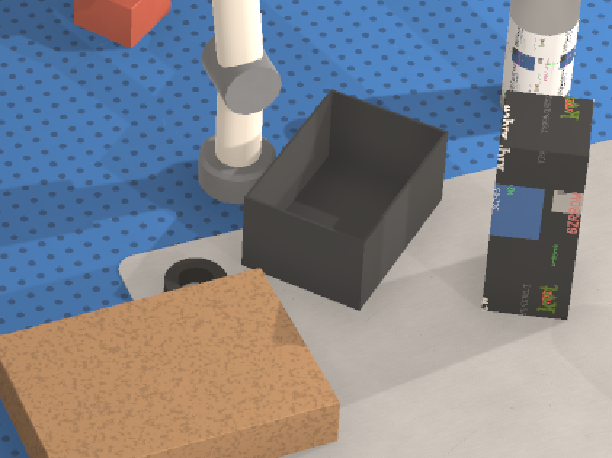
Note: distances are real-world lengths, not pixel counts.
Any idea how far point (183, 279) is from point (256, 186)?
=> Approximately 10 centimeters.
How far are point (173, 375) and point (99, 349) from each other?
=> 7 centimeters or so.
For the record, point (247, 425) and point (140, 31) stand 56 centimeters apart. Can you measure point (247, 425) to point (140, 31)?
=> Straight line: 56 centimeters.
